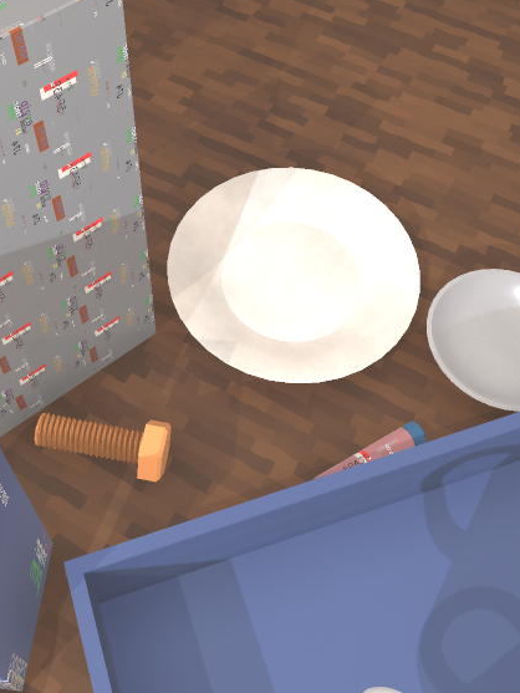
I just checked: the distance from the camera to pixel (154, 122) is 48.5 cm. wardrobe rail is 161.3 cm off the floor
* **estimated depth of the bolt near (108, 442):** 38.2 cm
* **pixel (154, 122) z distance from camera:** 48.5 cm
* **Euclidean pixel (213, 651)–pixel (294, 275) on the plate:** 17.8 cm
